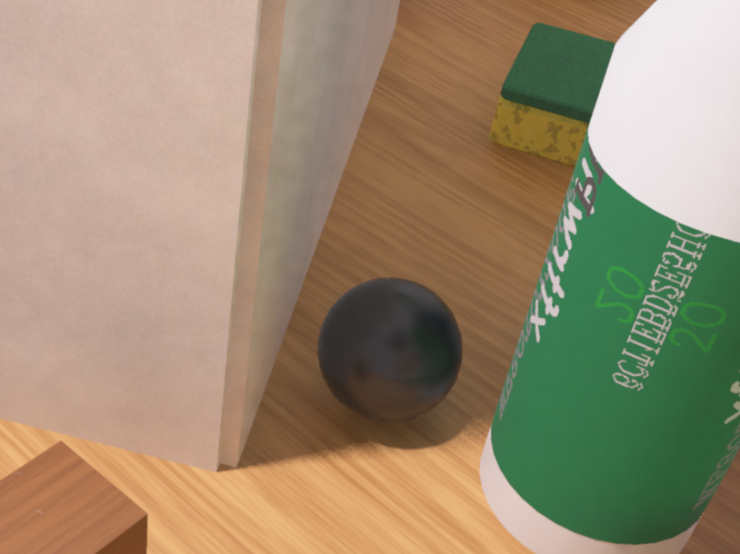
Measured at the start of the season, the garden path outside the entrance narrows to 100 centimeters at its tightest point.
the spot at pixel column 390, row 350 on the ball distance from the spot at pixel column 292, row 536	5.7 centimeters
